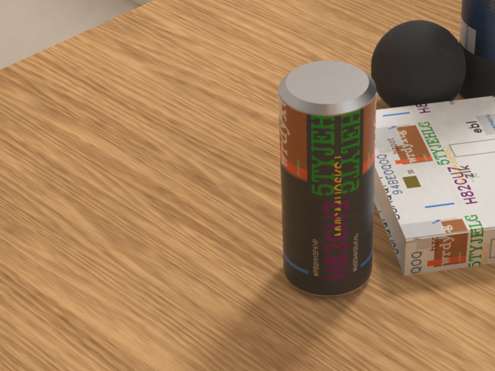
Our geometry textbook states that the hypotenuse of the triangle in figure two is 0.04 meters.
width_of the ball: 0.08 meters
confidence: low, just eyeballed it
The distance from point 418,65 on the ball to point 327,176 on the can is 0.196 meters.
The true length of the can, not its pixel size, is 0.139 meters.
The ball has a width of 0.064 meters.
